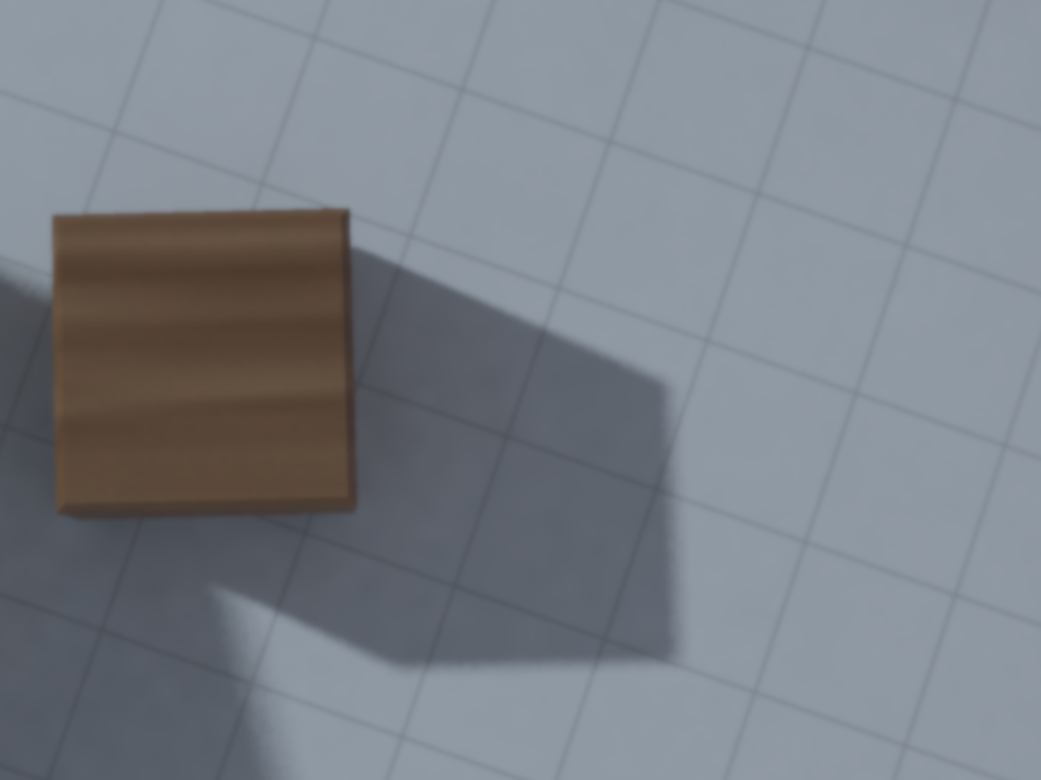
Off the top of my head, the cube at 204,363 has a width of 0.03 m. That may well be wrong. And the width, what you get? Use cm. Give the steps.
Distance ≈ 27.2 cm
Edge pixels: (54, 367), (354, 360)
Size in pixels = √((354 − 54)² + (367 − 360)²) = 300 px
Focal length ≈ 2870 px
Actual size = distance × size in pixels / focal length = 27.2 × 300 / 2870 = 2.8 cm
